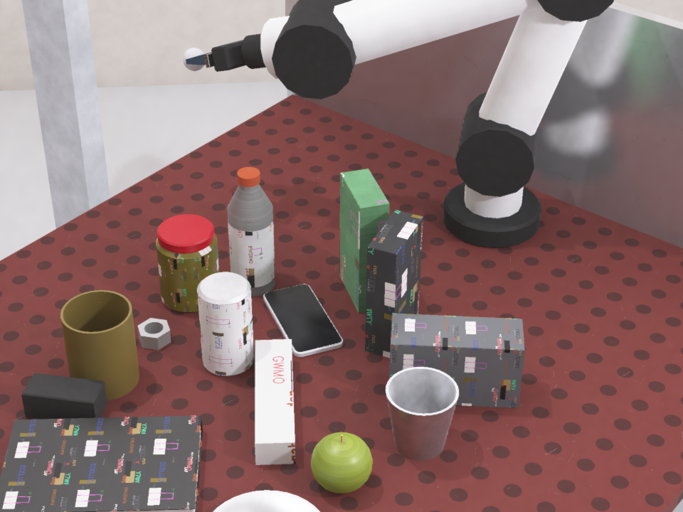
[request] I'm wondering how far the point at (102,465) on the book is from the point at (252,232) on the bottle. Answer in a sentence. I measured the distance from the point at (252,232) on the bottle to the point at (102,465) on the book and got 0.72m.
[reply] It comes to 0.72m.
